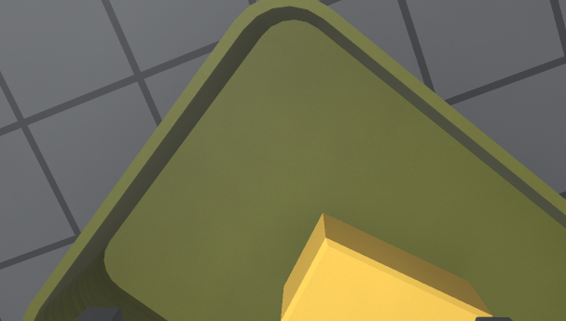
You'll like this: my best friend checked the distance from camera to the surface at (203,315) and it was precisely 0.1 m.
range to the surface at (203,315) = 0.1 m
